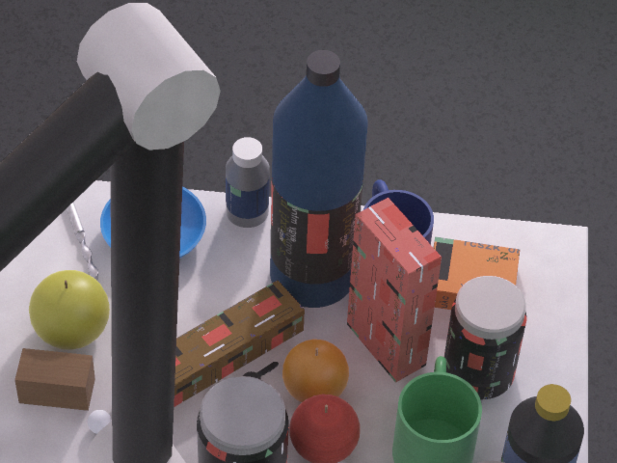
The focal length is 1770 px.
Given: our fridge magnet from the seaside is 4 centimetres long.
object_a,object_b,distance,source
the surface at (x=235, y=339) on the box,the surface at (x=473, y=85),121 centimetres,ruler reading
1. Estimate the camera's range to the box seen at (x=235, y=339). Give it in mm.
1722
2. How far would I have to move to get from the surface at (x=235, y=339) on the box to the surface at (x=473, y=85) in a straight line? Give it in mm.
1210
